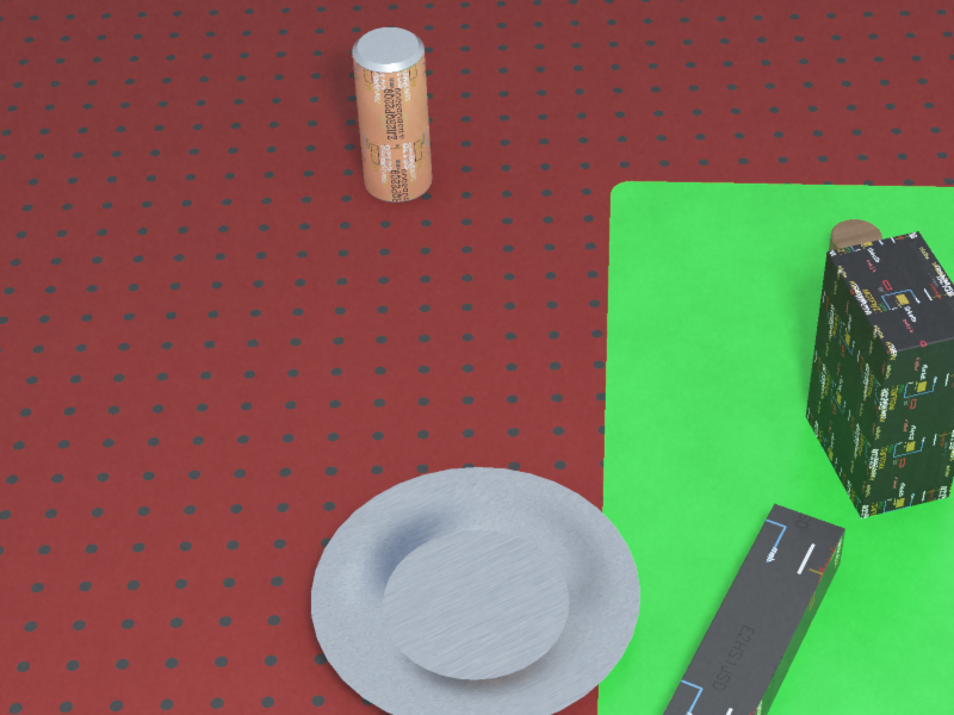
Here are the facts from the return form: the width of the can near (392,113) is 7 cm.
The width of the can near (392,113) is 7 cm.
